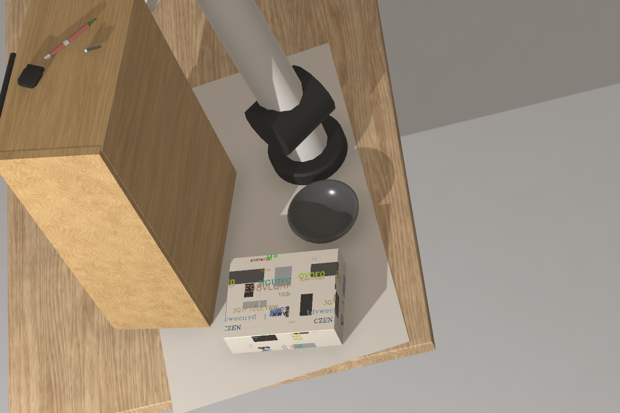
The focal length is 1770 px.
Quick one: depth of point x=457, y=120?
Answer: roughly 3.97 metres
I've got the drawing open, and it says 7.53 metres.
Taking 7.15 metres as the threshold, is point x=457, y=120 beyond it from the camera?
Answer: yes
